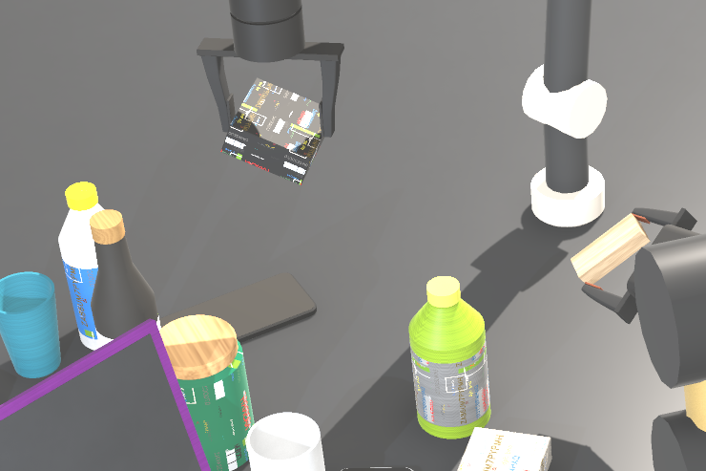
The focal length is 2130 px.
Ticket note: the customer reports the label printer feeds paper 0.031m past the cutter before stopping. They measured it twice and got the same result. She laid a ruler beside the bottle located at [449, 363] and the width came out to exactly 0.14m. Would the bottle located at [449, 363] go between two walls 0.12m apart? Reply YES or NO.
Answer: NO.
